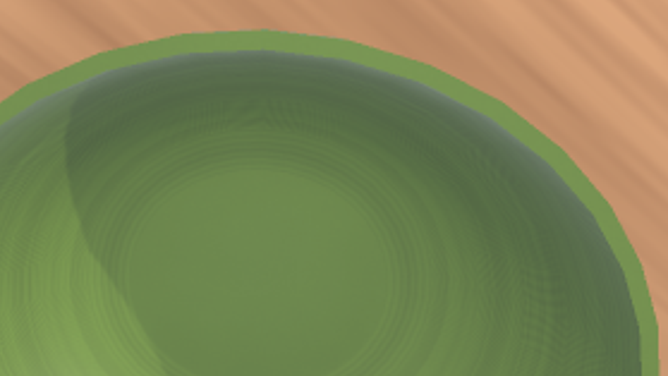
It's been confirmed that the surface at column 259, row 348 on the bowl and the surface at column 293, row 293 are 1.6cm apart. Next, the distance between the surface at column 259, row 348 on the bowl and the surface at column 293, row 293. I get 1.6cm.
